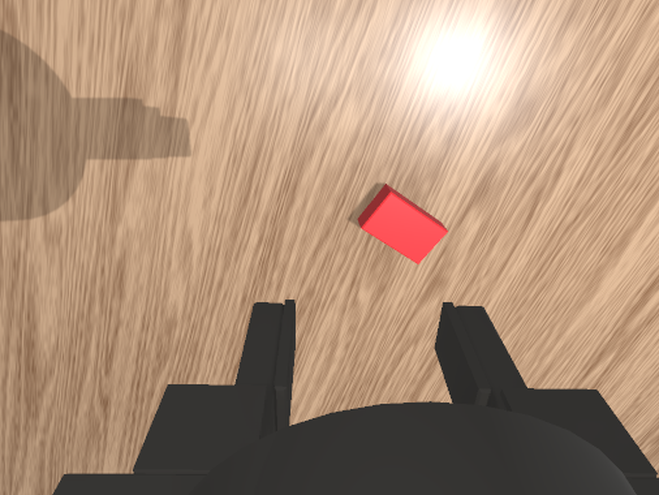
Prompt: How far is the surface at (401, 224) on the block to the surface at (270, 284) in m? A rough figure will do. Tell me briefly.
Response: Just about 0.09 meters.

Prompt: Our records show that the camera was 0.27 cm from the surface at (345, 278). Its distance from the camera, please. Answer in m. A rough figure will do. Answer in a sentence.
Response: It looks closer to 0.27 meters, so I'd double-check that 0.27 cm.

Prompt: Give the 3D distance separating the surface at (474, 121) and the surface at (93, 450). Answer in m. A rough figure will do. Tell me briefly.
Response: About 0.34 meters apart.

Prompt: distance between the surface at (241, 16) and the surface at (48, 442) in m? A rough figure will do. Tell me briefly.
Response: Roughly 0.31 meters in a straight line.

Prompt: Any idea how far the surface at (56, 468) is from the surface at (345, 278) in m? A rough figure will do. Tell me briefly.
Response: roughly 0.26 meters

